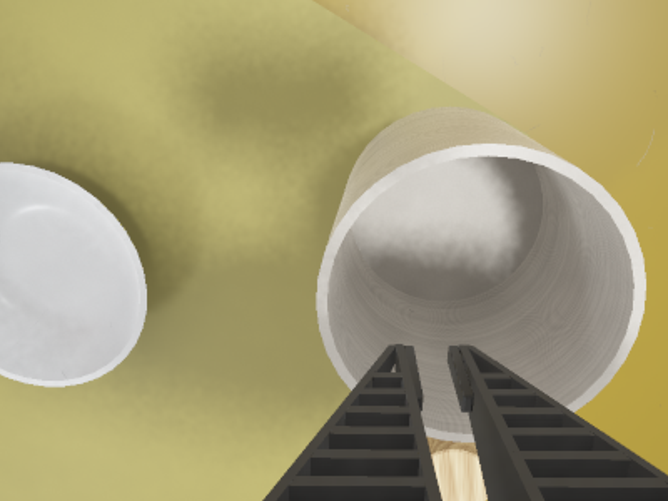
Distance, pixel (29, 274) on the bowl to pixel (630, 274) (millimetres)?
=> 254
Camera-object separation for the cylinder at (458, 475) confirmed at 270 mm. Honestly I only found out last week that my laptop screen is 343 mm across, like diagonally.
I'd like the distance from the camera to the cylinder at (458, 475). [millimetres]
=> 270
